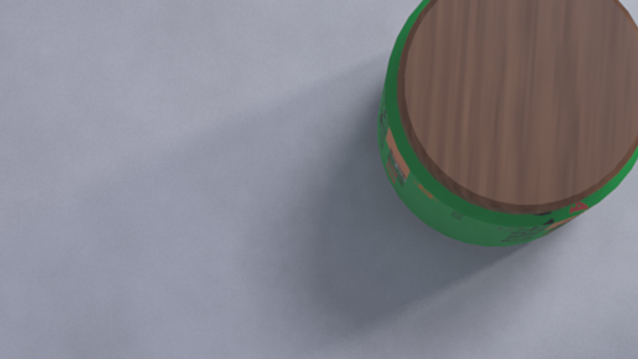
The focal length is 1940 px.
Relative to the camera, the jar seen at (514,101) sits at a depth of 60.9 centimetres.
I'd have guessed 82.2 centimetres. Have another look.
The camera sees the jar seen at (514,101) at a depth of 60.9 centimetres.
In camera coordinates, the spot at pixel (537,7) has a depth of 61.2 centimetres.
